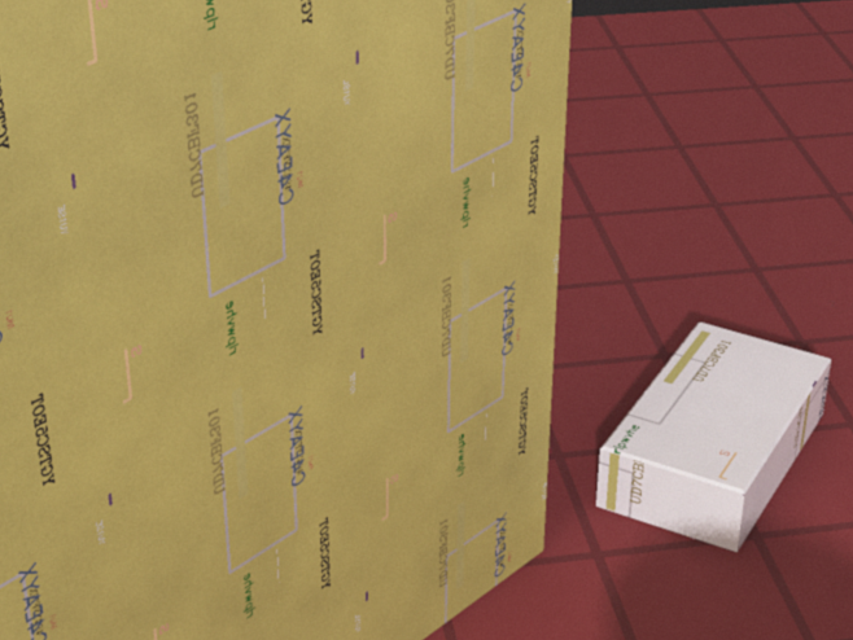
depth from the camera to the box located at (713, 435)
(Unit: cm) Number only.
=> 54
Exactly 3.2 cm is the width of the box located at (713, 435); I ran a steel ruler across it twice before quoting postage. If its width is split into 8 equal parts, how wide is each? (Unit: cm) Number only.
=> 0.4
